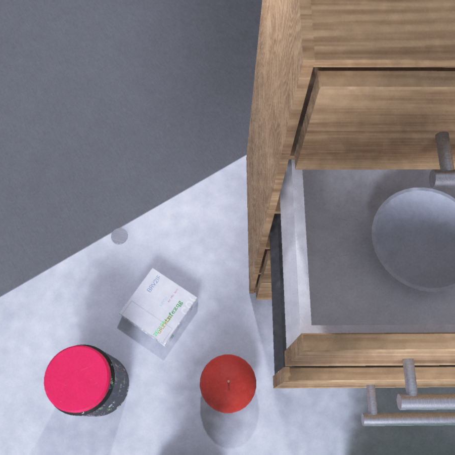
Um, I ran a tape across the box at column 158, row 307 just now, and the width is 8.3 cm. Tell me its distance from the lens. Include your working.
Real size ≈ 8.3 cm (from the question)
Endpoints: (135, 290), (182, 323)
Size in the image = sqrt((182 - 135)^2 + (323 - 290)^2) = 57 px
Focal length ≈ 540 px
Depth = focal length * real size / size in the image = 540 * 8.3 / 57 = 78.6 cm
